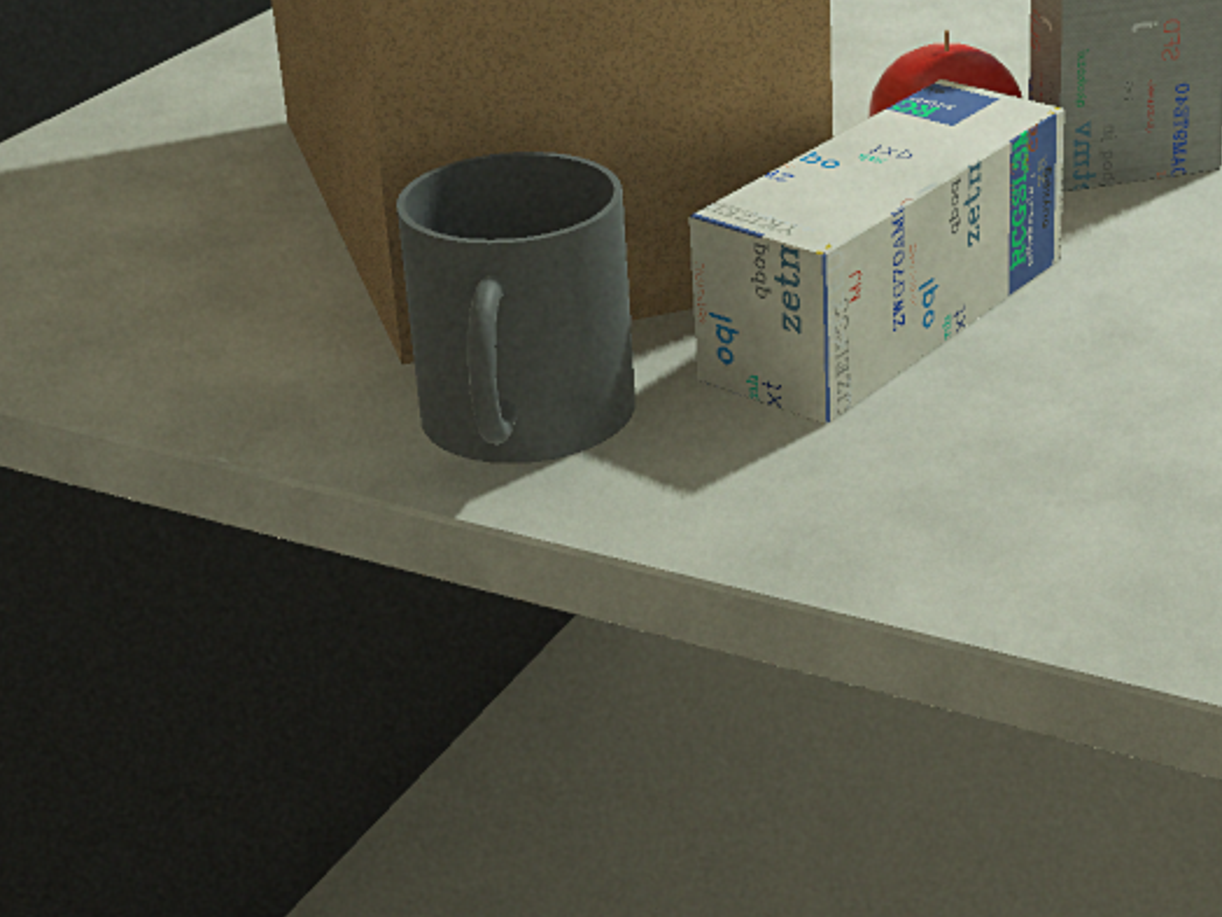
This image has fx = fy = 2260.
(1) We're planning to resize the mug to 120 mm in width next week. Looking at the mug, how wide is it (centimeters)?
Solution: 8.5
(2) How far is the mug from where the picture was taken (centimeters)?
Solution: 86.4
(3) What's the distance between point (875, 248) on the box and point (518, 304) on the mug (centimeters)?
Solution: 14.7
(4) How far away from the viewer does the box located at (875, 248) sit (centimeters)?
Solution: 91.7
